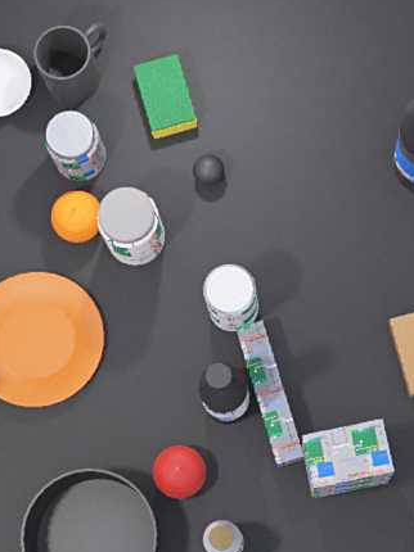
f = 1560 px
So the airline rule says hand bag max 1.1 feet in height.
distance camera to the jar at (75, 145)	6.7 feet
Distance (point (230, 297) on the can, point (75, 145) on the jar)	0.9 feet
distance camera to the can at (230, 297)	6.4 feet
